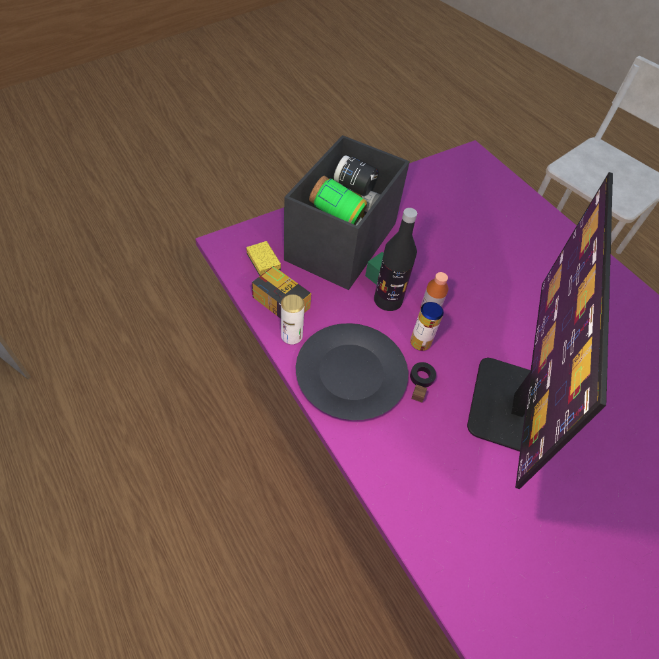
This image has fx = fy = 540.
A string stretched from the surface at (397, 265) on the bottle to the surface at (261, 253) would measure 39.1 cm.
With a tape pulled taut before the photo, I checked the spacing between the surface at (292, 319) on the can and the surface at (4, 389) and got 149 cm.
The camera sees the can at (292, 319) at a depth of 122.2 cm.
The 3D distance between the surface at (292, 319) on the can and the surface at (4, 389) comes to 149 cm.
